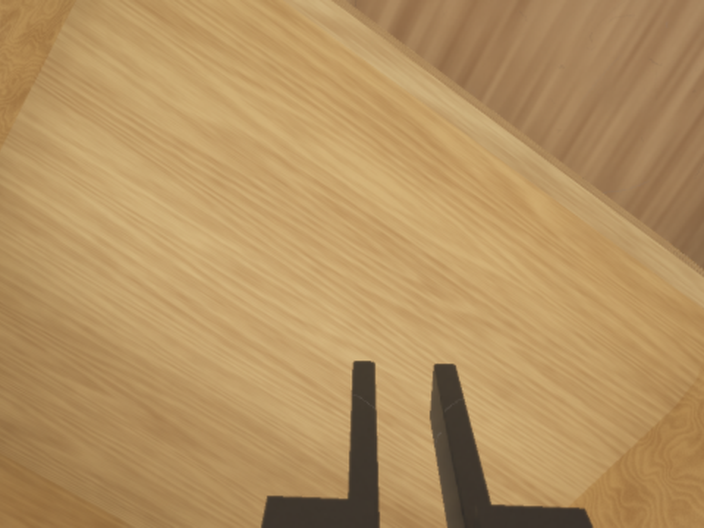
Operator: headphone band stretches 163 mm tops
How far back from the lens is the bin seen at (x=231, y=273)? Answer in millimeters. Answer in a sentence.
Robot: I'd say 262 mm.
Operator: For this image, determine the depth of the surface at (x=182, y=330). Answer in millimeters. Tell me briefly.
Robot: Close to 272 mm.
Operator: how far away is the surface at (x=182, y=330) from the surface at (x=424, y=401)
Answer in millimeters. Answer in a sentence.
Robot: They're about 103 mm apart.
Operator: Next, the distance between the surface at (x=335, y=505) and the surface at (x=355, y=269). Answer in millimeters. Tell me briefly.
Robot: Just about 172 mm.
